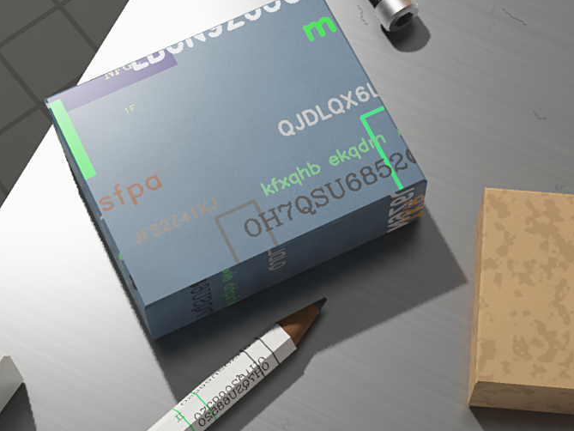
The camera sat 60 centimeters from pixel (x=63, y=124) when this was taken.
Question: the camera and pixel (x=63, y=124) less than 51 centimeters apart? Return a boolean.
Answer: false

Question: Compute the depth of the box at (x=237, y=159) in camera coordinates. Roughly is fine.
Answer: approx. 59 centimeters

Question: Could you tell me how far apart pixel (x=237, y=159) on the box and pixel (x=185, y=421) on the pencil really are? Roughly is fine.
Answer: approx. 10 centimeters

